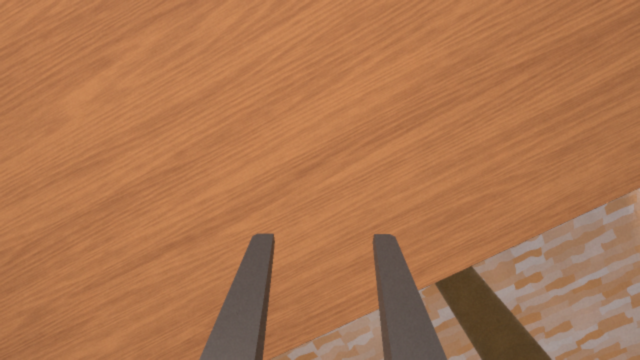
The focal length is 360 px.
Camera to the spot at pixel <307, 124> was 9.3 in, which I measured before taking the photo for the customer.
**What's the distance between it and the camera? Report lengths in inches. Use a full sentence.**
The depth at the spot at pixel <307, 124> is 9.3 in.

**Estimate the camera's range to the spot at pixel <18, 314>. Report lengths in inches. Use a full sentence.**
The distance from the camera to the spot at pixel <18, 314> is 10.5 in.

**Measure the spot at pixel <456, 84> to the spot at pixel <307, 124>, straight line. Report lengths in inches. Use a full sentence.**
Measured in 3D, the distance from the spot at pixel <456, 84> to the spot at pixel <307, 124> is 4 in.

